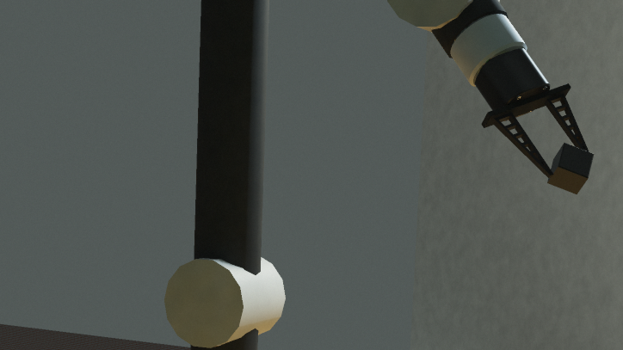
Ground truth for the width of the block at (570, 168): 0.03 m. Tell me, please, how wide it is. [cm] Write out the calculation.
Actual size = 3.0 cm (your figure)
There's nothing to calculate: the width is 3.0 cm.
